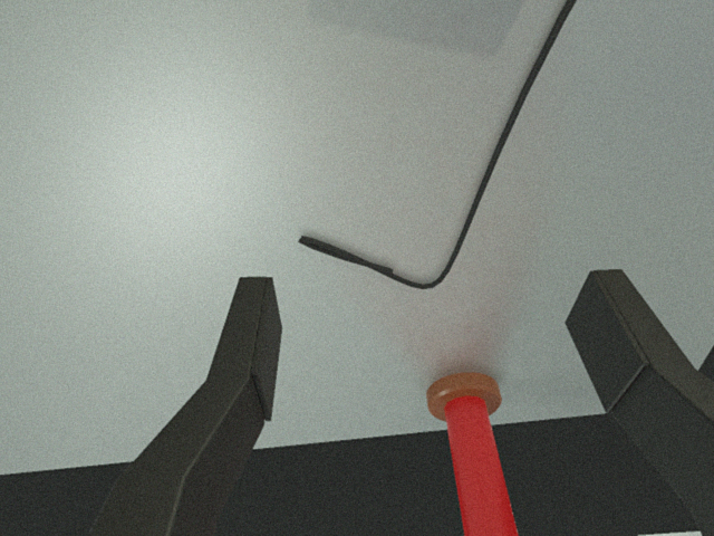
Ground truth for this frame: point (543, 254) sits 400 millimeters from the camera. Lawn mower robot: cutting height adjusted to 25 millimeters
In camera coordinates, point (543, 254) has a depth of 400 millimeters.
